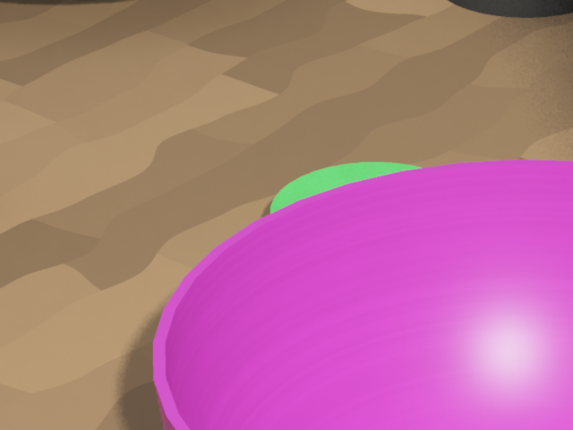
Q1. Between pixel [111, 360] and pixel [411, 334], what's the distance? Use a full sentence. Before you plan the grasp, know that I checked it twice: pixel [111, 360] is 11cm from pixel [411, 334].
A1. A string stretched from pixel [111, 360] to pixel [411, 334] would measure 11cm.

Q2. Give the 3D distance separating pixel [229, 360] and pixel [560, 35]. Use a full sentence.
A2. The Euclidean distance from pixel [229, 360] to pixel [560, 35] measures 34.3cm.

